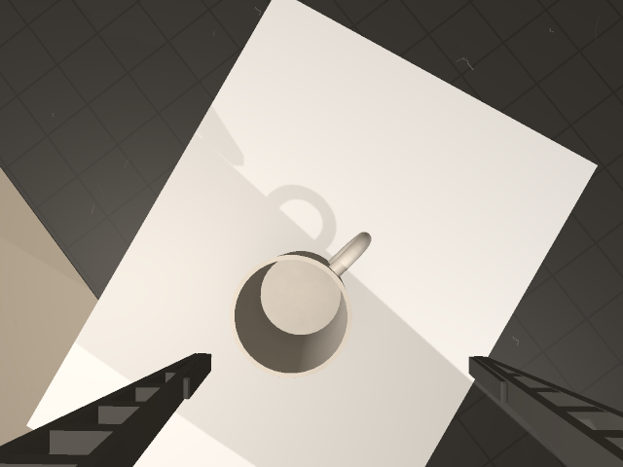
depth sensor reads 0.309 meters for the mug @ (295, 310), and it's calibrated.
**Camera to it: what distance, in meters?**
0.309 meters from the camera.

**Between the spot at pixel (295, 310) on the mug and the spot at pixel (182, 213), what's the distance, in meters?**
It comes to 0.121 meters.

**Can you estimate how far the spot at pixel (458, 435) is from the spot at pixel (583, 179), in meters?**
I get 0.225 meters.

